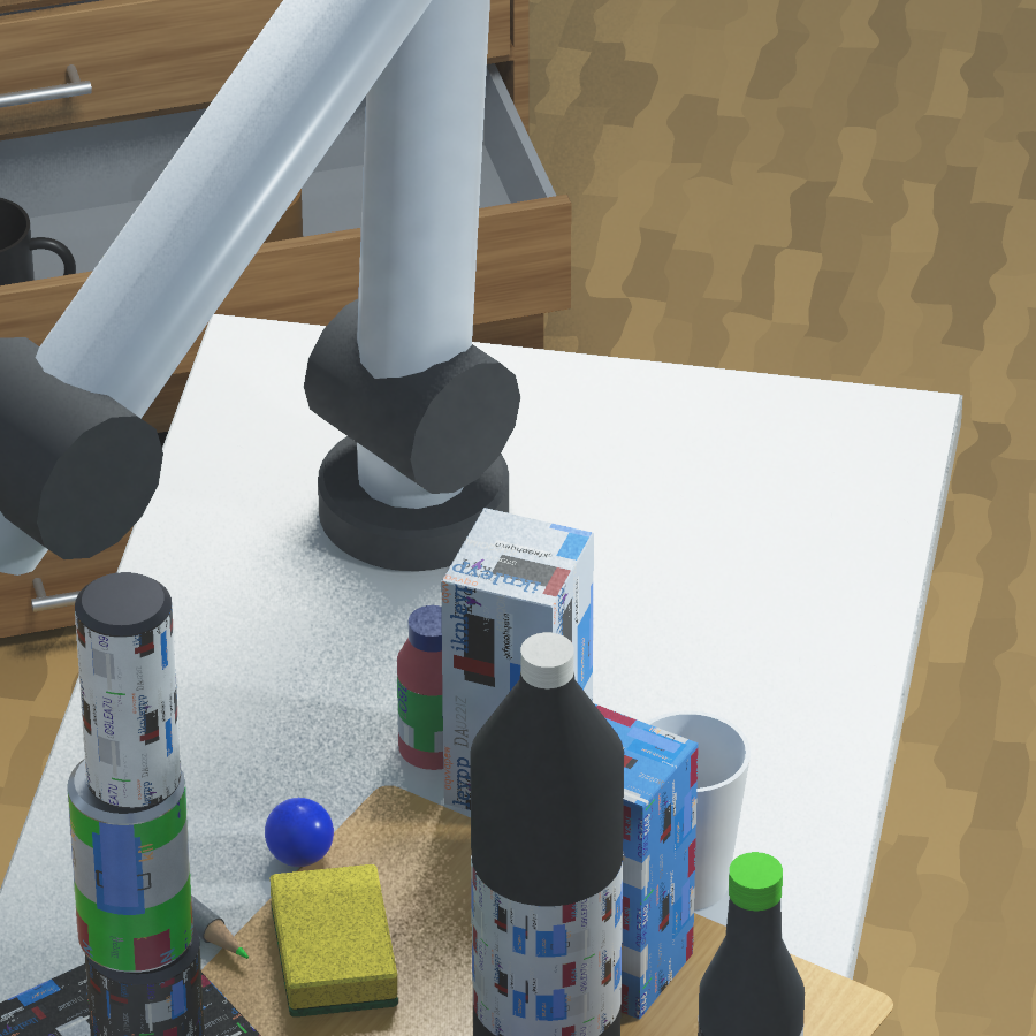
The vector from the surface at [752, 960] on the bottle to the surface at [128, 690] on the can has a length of 39 cm.
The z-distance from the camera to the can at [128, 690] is 308 cm.
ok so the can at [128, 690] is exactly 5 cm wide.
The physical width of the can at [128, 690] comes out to 5 cm.
